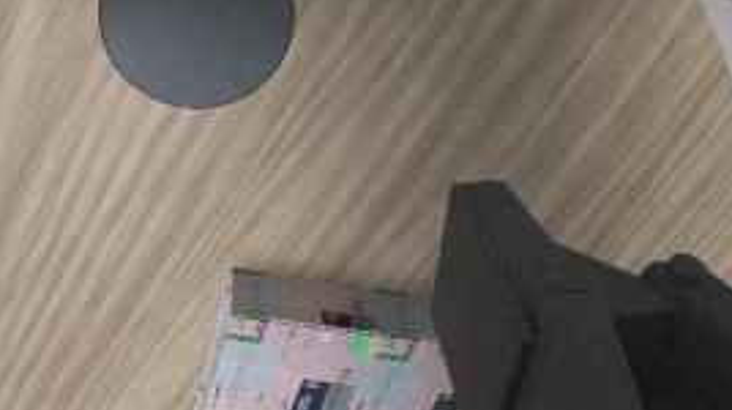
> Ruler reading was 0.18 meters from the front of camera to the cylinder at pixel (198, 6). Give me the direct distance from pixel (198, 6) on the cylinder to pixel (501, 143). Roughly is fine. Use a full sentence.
The 3D distance between pixel (198, 6) on the cylinder and pixel (501, 143) comes to 0.13 meters.
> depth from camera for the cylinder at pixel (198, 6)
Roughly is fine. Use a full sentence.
The distance from the camera to the cylinder at pixel (198, 6) is 0.18 meters.
